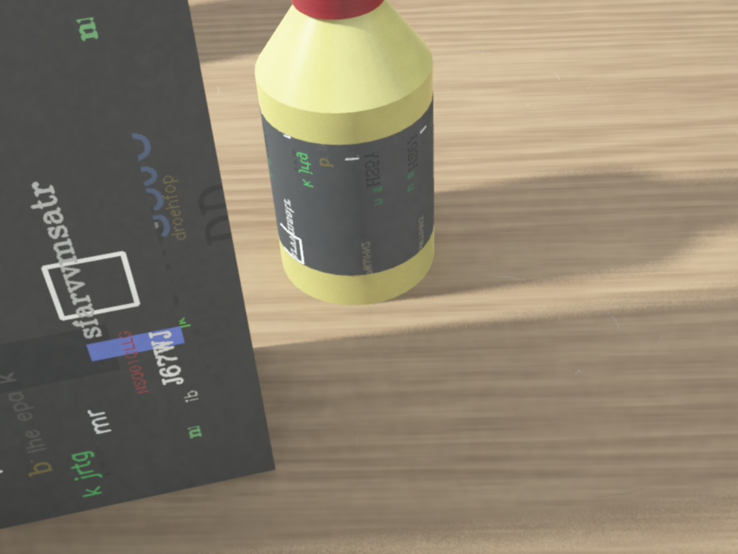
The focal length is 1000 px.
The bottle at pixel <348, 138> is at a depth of 32 cm.
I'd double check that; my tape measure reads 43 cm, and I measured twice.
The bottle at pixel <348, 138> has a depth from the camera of 43 cm.
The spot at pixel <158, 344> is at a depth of 36 cm.
